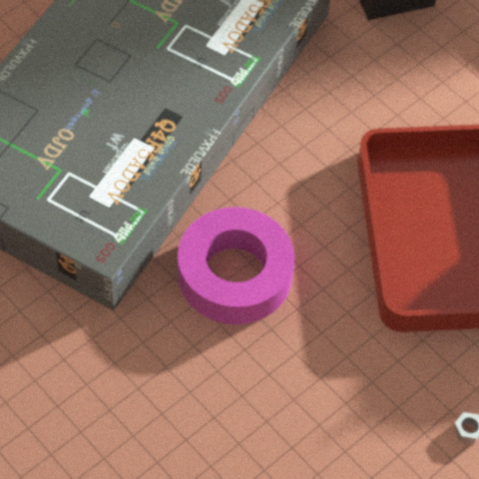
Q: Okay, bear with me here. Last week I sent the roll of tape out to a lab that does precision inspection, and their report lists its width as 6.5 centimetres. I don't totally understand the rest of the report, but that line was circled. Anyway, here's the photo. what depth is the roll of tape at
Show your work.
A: Actual size ≈ 6.5 cm (as stated)
Edges: (178, 265), (292, 265)
Size in pixels = 292 − 178 = 114 px
Focal length ≈ 1440 px
Distance = focal length × actual size / size in pixels = 1440 × 6.5 / 114 = 82.1 cm
